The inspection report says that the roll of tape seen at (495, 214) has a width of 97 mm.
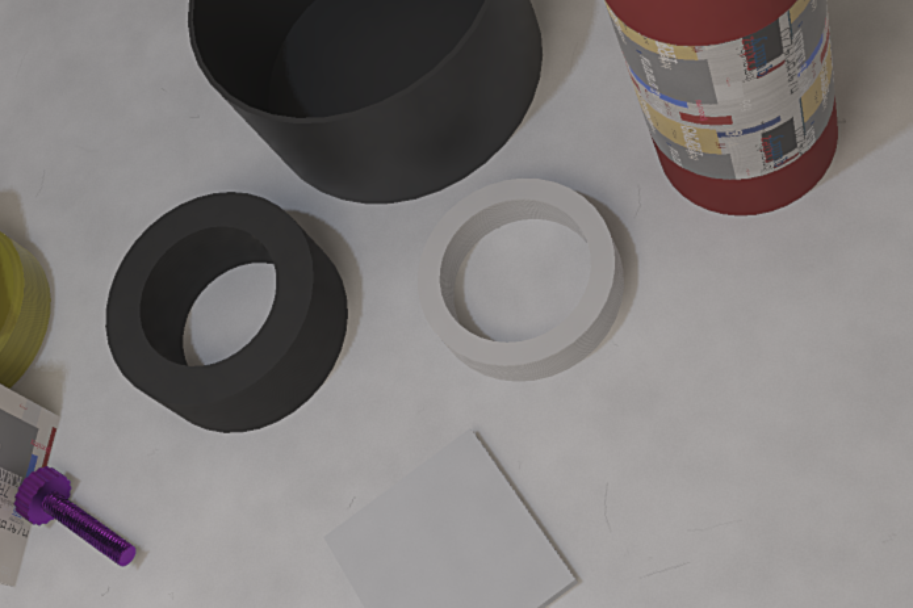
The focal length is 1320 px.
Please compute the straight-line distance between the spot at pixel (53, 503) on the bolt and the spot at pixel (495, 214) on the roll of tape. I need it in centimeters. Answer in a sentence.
It comes to 27 centimeters.
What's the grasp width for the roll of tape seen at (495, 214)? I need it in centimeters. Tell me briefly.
9.7 centimeters
